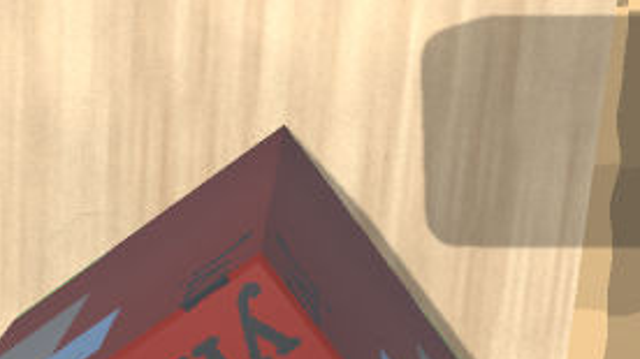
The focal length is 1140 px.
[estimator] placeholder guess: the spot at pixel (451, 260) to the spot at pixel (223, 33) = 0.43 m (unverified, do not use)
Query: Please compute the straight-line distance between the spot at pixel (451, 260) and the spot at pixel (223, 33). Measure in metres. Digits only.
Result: 0.065
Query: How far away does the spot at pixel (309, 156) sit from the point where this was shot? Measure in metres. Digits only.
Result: 0.229
